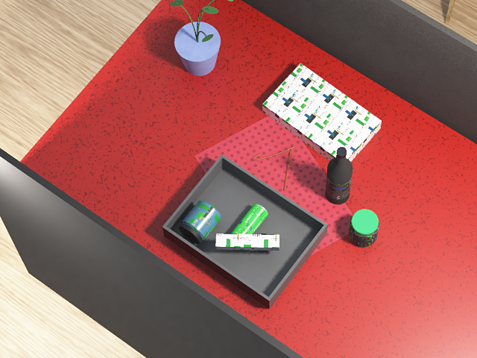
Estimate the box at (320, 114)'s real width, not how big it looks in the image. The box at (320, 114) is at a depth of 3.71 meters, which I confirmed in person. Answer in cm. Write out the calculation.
Distance from the camera = 371.0 cm (as stated)
Opposite edges: (303, 141), (339, 91)
Size in pixels = sqrt((339 - 303)**2 + (141 - 91)**2) = 62 px
Focal length ~ 1300 px
Physical size = distance from the camera * size in pixels / focal length = 371.0 * 62 / 1300 = 17.7 cm
